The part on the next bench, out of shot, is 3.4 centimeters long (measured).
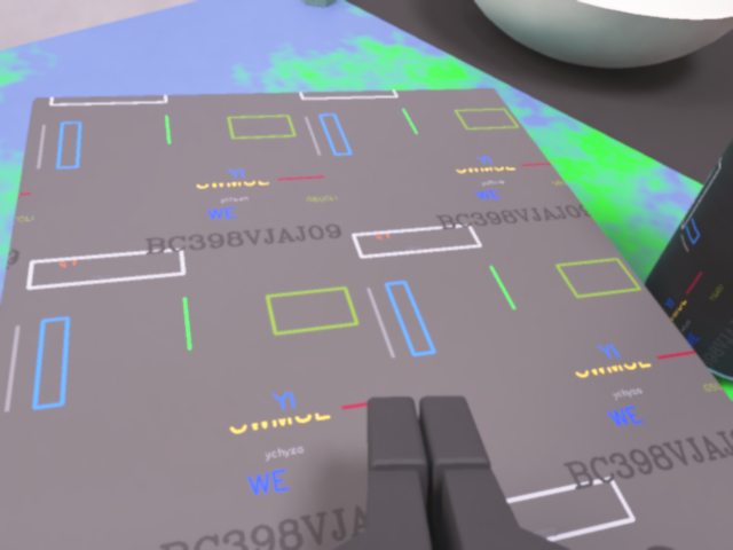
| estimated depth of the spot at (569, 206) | 20.9 centimeters |
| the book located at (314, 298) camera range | 16.6 centimeters |
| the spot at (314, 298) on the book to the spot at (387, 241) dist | 3.2 centimeters |
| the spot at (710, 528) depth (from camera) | 13.4 centimeters |
